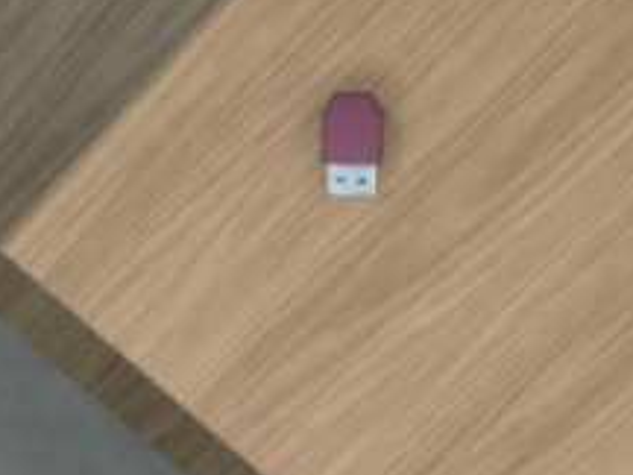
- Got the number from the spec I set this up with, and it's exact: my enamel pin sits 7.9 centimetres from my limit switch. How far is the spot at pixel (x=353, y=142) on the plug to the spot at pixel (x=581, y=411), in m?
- That's roughly 0.118 m.
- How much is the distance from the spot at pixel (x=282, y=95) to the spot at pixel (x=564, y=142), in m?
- Looks like 0.086 m.
